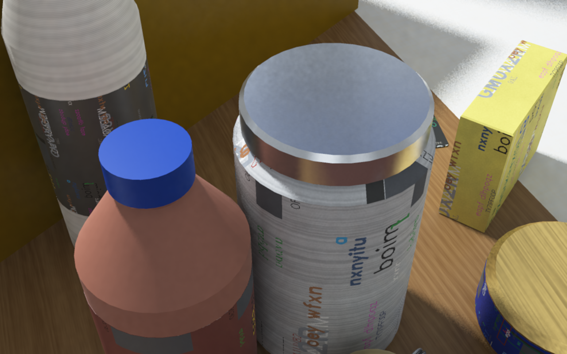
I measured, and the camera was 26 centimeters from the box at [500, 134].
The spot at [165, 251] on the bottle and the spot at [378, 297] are 8.1 centimeters apart.
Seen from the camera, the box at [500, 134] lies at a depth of 26 centimeters.
